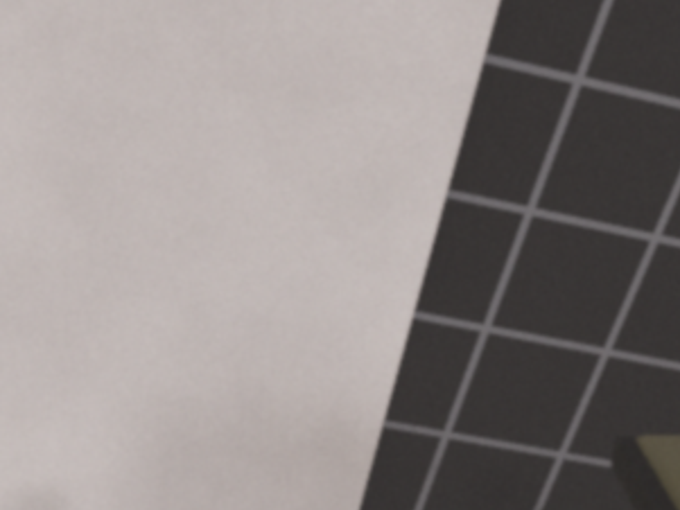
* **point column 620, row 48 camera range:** 5.8 in
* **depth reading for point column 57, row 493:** 6.6 in
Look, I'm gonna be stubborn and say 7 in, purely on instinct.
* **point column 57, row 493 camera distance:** 6.6 in
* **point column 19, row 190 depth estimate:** 5.6 in
